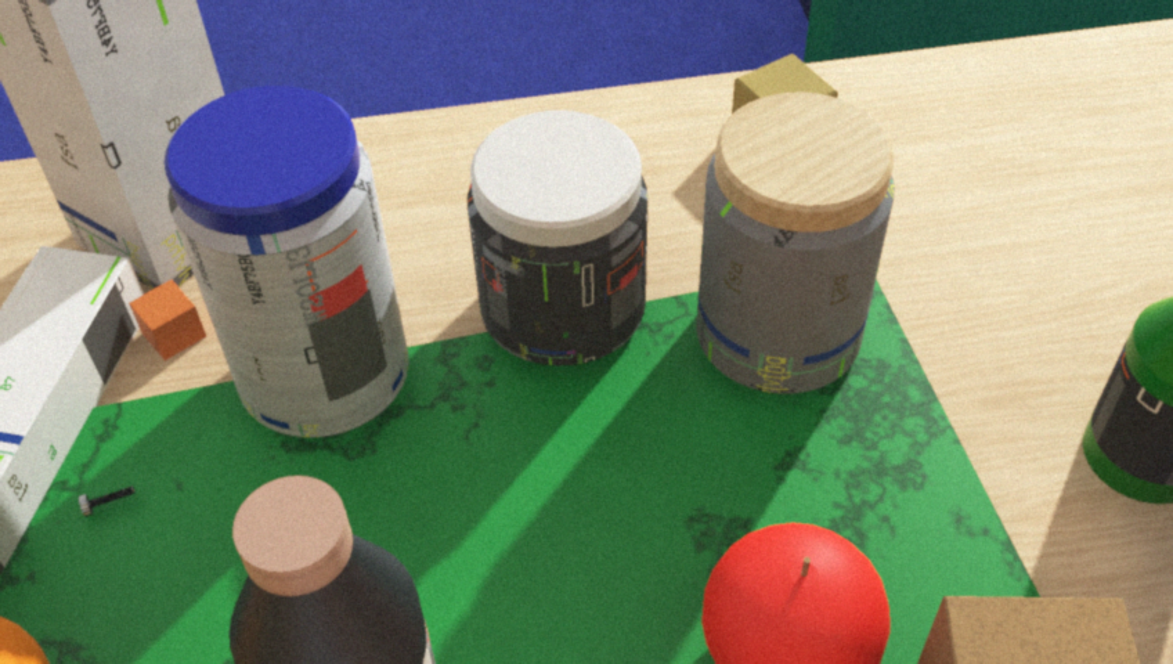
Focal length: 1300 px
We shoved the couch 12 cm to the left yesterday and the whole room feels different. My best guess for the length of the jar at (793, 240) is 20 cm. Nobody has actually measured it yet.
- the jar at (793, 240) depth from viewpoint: 52 cm.
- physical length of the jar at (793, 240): 13 cm.
